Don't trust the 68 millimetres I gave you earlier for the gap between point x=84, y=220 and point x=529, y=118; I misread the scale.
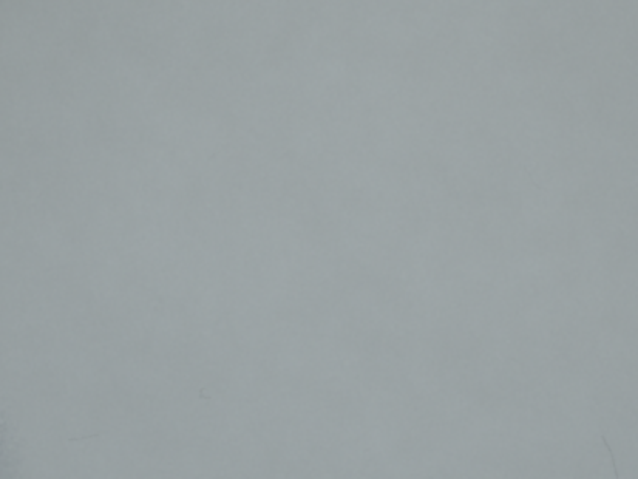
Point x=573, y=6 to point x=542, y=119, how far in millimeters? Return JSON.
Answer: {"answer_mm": 22}
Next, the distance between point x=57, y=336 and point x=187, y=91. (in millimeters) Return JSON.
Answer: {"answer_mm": 59}
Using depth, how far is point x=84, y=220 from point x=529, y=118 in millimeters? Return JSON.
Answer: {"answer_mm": 93}
